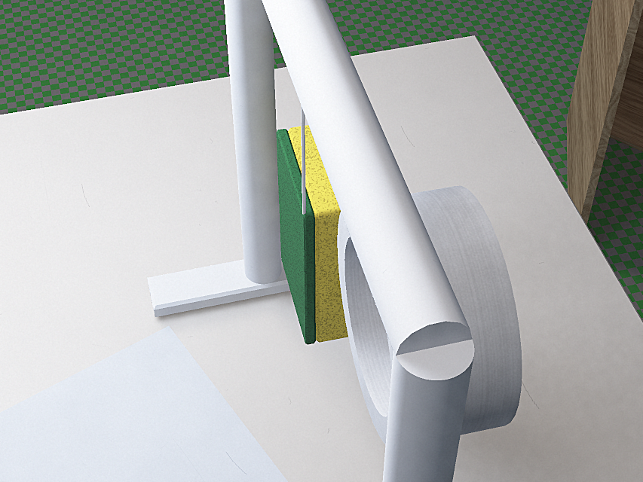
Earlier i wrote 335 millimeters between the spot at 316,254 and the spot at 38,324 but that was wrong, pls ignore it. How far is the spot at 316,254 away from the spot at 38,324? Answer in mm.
270 millimeters.
